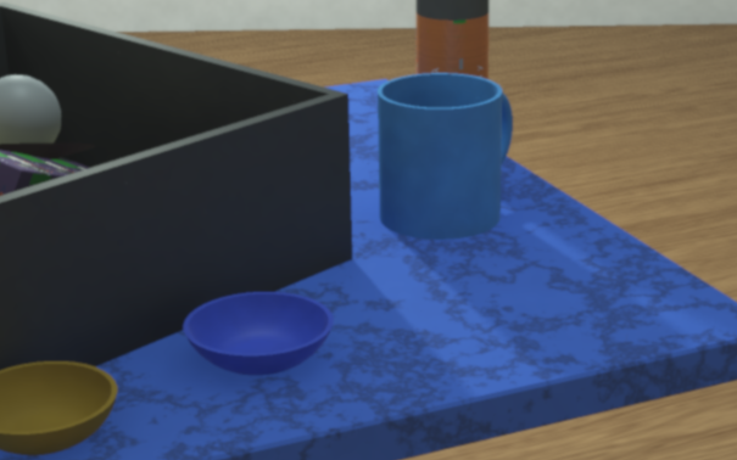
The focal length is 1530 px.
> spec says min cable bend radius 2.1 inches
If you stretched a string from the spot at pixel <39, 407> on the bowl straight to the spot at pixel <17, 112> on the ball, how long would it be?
9.5 inches
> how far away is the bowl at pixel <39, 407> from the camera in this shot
33.9 inches
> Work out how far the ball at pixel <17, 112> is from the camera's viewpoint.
40.1 inches
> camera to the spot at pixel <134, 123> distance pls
46.7 inches
